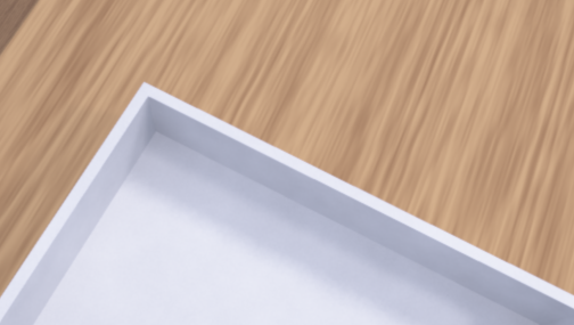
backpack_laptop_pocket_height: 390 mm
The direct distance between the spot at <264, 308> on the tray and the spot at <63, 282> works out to 82 mm.
